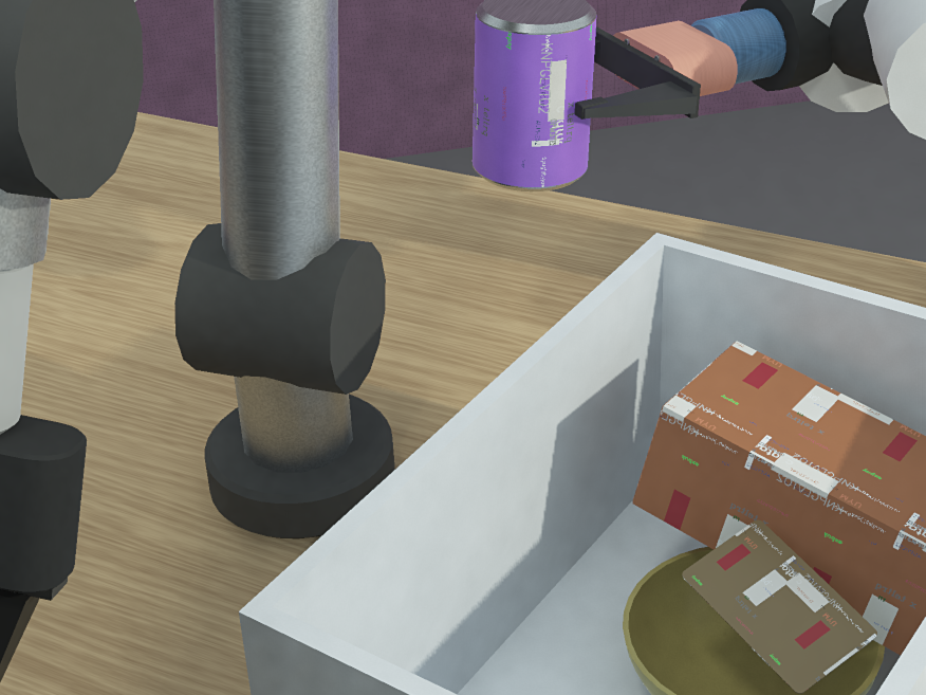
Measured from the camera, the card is 84.1 cm away.
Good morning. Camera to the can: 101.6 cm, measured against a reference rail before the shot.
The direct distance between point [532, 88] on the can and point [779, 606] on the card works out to 34.9 cm.
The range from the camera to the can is 101.6 cm.
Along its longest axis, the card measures 8.4 cm.
